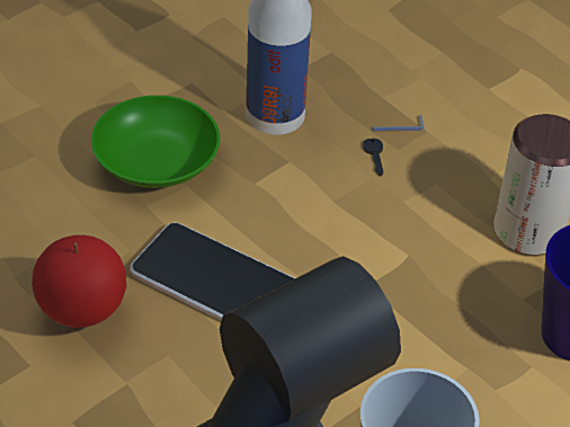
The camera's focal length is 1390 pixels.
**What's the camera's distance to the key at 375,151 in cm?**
135.6 centimeters or so.

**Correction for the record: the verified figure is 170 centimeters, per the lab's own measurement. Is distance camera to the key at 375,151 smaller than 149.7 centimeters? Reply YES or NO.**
NO

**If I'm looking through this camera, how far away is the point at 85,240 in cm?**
146.7 centimeters.

